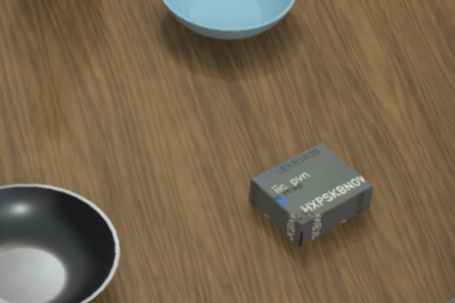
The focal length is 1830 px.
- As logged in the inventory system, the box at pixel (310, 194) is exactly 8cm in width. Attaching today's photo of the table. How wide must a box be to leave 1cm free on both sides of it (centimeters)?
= 10
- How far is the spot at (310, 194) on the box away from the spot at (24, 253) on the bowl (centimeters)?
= 23
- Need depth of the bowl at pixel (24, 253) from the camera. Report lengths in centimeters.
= 145
